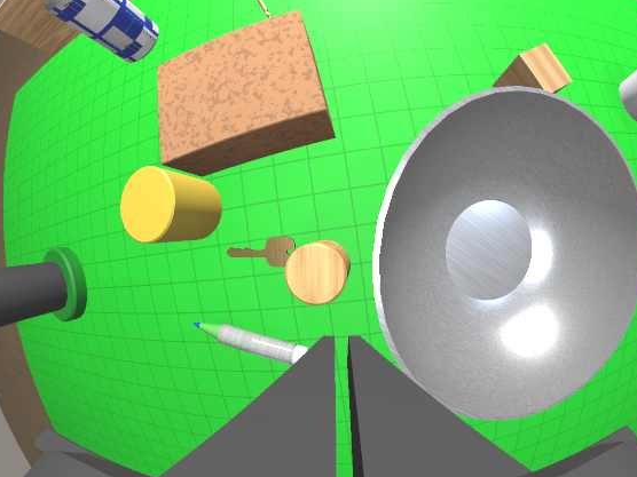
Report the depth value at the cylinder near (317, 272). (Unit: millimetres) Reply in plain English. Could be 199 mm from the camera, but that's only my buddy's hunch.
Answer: Maybe 169 mm.
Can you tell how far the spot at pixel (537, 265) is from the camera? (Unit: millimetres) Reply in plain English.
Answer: Around 185 mm.
